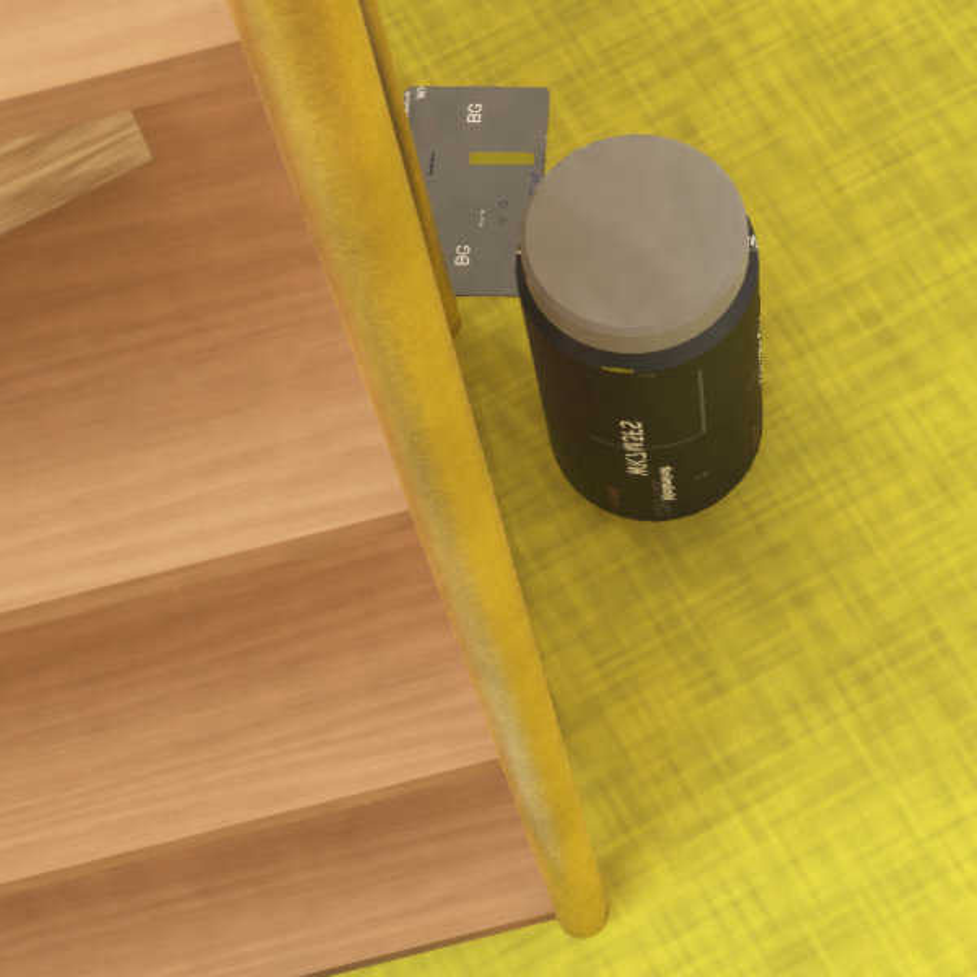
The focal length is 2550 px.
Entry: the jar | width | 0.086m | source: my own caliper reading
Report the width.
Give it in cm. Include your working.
True size = 8.6 cm (your figure)
So the width is 8.6 cm.
